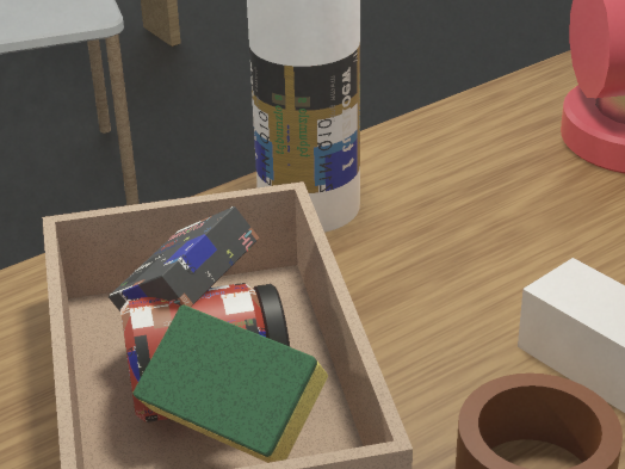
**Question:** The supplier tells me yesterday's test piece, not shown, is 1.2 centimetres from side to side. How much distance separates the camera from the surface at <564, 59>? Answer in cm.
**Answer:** 127.8 centimetres

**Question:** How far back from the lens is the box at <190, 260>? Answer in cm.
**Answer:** 81 centimetres

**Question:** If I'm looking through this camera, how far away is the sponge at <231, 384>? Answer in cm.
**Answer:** 73.5 centimetres

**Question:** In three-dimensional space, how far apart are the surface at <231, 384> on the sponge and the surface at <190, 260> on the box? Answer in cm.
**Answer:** 11 centimetres

